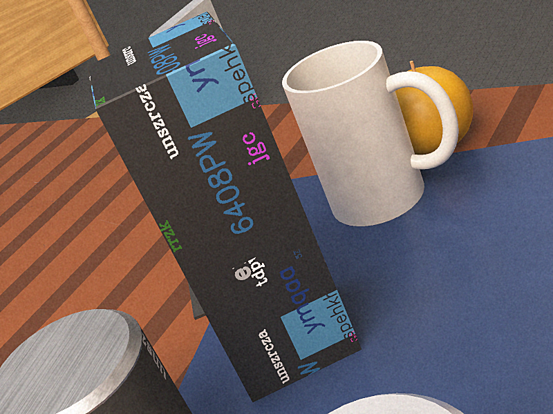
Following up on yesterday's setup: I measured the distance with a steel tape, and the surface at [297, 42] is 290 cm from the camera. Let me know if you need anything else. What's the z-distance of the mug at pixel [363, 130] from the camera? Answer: About 50.8 cm.
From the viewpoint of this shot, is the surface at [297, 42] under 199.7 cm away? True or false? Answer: False.
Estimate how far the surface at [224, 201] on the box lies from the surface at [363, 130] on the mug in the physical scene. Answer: About 15.3 cm.
